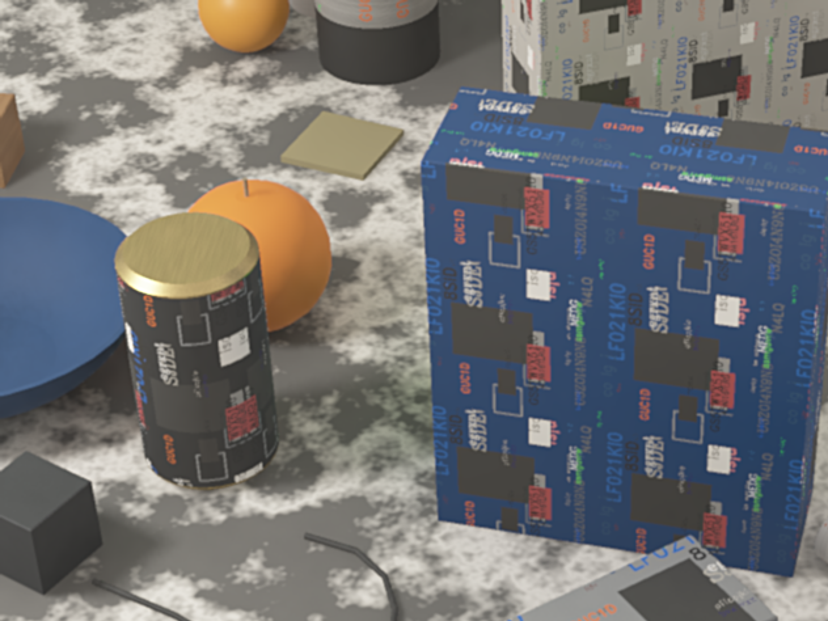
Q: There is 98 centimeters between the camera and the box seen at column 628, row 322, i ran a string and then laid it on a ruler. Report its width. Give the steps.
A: Distance = 98.0 cm (your figure)
Edges: (427, 307), (825, 355)
Size in pixels = √((825 − 427)² + (355 − 307)²) = 401 px
Focal length ≈ 2240 px
Actual size = distance × size in pixels ÷ focal length = 98.0 × 401 ÷ 2240 = 17.5 cm
